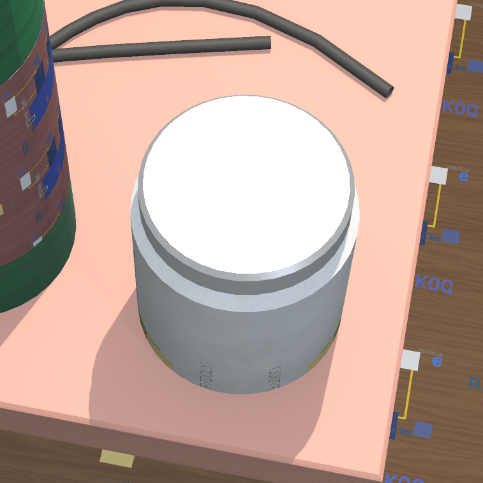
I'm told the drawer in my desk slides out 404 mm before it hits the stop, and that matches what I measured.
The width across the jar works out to 84 mm.
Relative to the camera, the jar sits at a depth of 540 mm.
